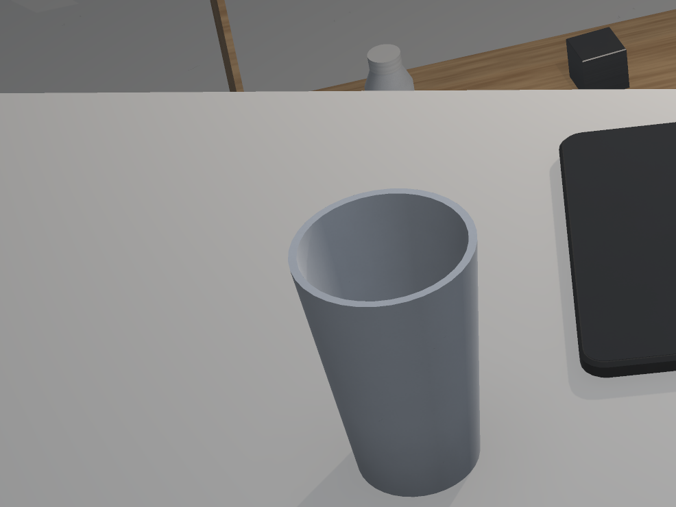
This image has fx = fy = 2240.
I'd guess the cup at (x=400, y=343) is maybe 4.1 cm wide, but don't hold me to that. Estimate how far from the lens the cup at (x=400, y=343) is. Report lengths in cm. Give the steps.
True size ≈ 5.7 cm
Edge pixels: (315, 343), (477, 341)
Size in the image = √((477 − 315)² + (343 − 341)²) = 162 px
Depth = focal length × true size ÷ size in the image = 2240 × 5.7 ÷ 162 = 78.8 cm
